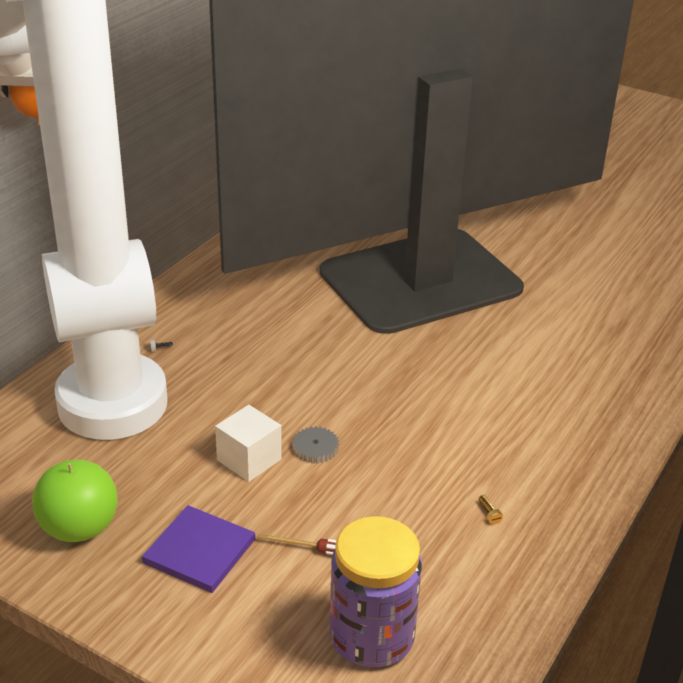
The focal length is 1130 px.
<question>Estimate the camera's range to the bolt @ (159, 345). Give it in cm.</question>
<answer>about 129.3 centimetres</answer>
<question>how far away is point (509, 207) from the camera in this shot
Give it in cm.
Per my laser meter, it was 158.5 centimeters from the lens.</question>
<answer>158.5 centimetres</answer>
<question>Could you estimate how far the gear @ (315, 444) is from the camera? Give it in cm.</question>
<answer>about 116 centimetres</answer>
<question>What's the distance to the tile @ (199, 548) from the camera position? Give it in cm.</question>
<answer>about 104 centimetres</answer>
